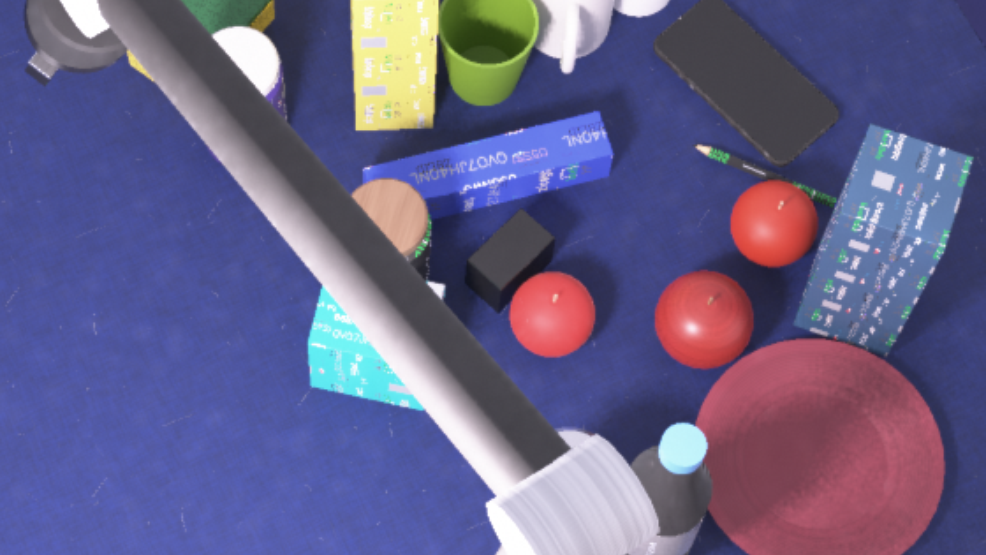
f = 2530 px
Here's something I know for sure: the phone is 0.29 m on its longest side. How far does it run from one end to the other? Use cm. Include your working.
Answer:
Real size = 29.0 cm (your figure)
No estimate is needed, so the answer is 29.0 cm.
